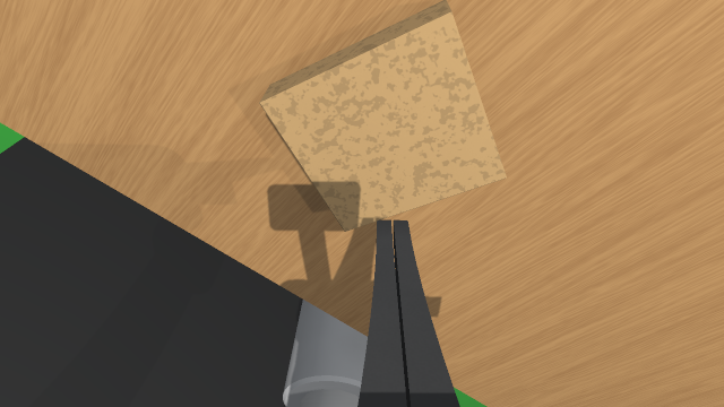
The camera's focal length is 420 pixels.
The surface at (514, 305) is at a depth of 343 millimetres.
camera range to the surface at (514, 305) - 343 millimetres.
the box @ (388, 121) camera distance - 218 millimetres.
